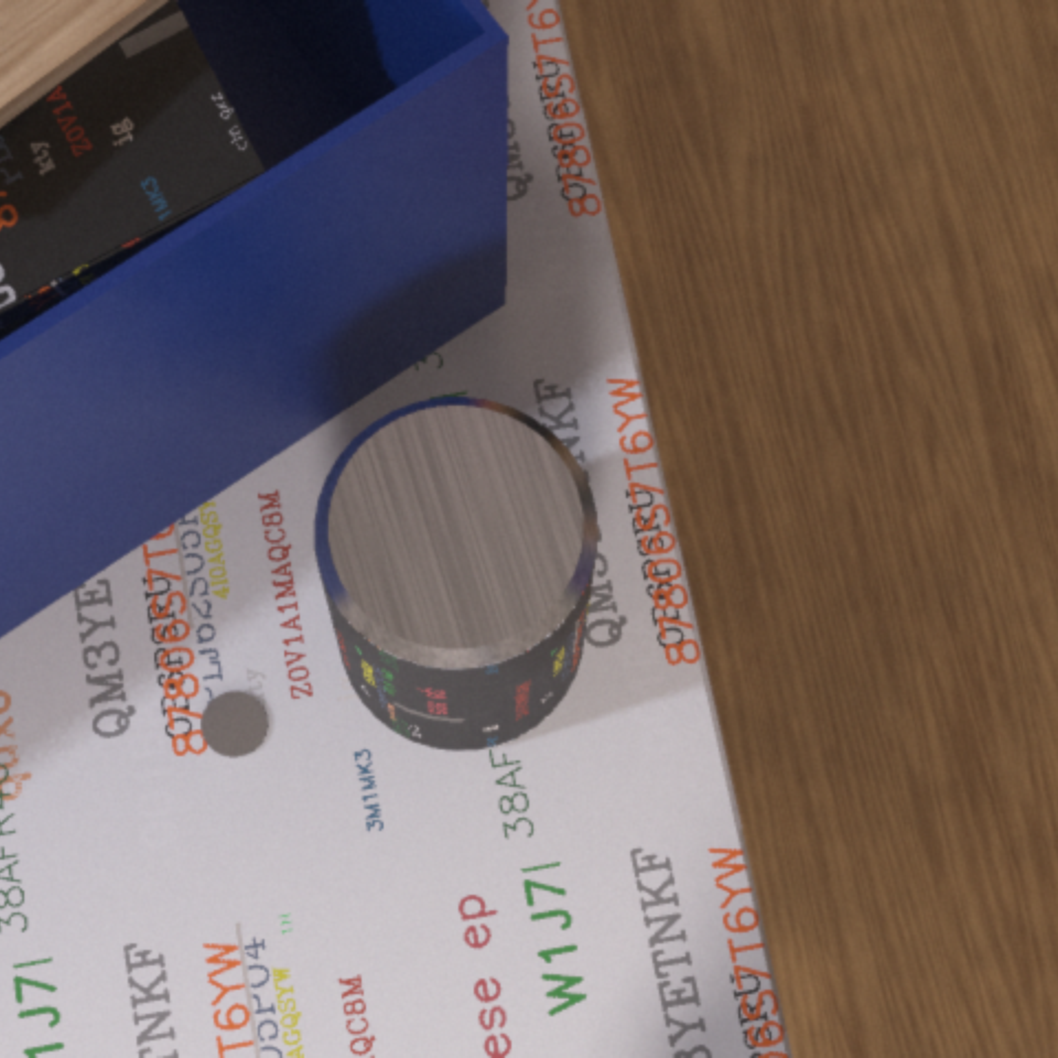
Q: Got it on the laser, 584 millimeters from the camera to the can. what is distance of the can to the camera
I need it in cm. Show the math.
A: Distance = 58.4 cm, as given
No estimate is needed, so the answer is 58.4 cm.
